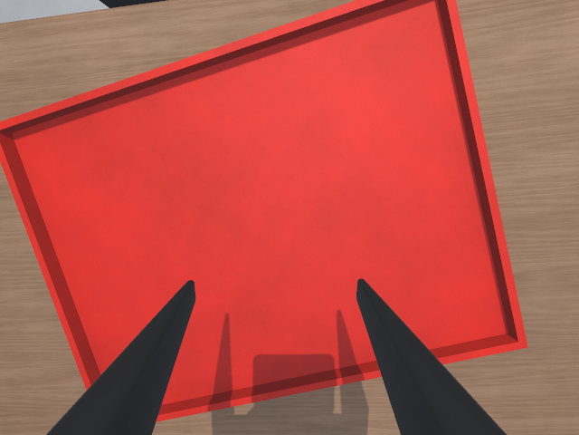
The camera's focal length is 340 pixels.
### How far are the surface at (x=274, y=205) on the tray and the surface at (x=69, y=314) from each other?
About 6.5 inches

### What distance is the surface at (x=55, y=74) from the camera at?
About 8.9 inches

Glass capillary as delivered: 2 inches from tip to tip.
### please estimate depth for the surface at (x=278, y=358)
About 9.4 inches

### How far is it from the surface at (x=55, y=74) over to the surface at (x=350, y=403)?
About 11.9 inches

